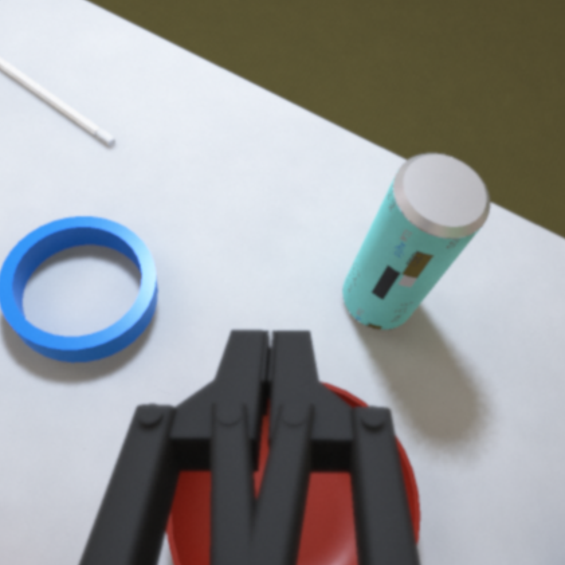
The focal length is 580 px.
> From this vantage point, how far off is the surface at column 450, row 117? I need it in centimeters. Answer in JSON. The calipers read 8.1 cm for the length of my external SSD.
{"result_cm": 133.3}
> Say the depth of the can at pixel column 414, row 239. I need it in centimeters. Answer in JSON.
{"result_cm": 29.8}
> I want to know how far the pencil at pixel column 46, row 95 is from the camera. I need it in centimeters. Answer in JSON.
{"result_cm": 45}
